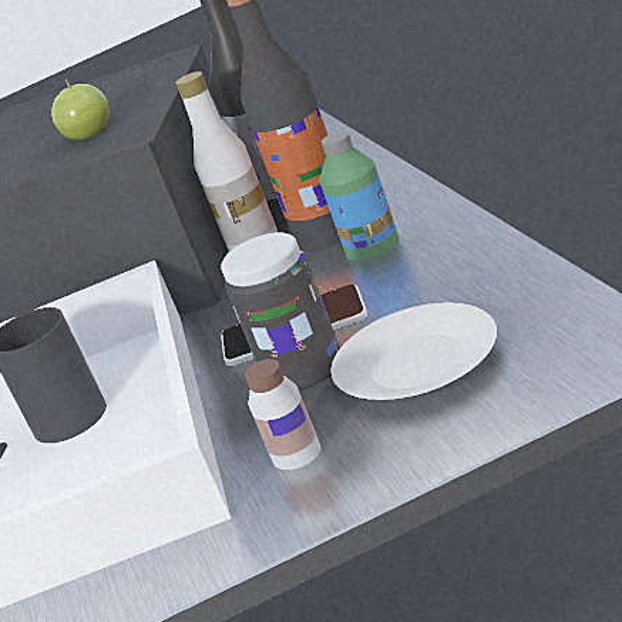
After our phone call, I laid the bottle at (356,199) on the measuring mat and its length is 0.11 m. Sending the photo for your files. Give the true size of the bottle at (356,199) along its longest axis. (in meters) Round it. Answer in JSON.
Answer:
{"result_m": 0.11}
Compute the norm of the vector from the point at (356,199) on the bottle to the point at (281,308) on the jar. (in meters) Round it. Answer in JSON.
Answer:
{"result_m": 0.19}
